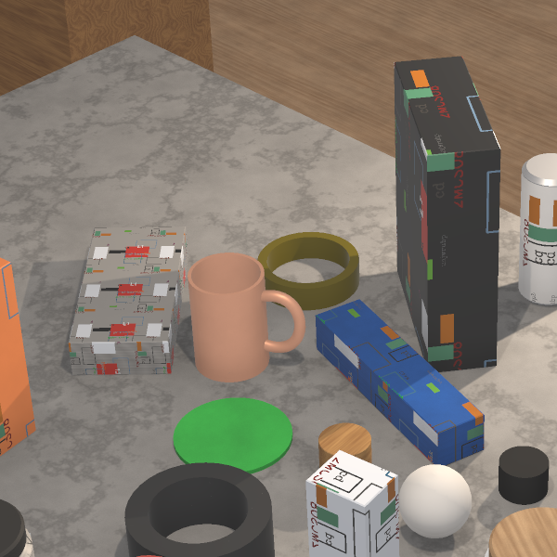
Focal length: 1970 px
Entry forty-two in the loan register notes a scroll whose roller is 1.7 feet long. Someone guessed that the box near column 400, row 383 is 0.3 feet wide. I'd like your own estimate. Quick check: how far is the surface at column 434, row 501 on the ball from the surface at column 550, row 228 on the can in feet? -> 1.1
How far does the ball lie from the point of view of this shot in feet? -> 4.9
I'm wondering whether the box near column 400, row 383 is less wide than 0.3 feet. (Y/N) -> Y
